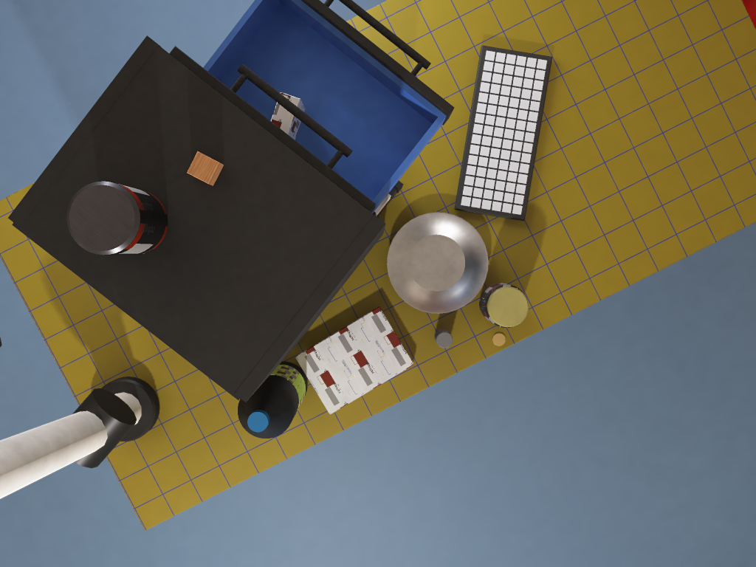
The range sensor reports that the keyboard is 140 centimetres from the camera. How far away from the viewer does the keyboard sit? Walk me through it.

Distance ≈ 140.0 cm (as stated)
Answer: 140.0 cm
